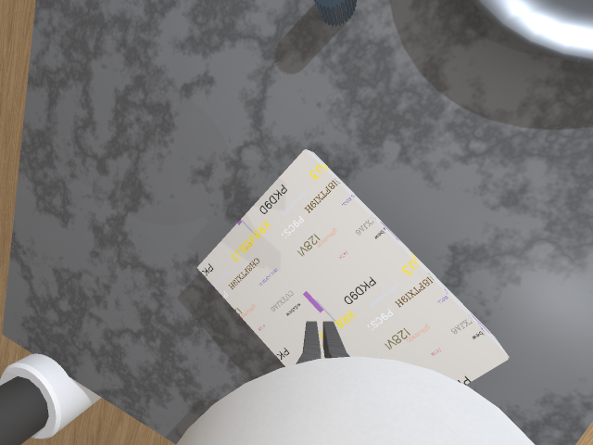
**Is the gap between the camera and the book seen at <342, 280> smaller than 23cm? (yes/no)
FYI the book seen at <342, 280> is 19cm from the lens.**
yes

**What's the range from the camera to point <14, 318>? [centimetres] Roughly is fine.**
33

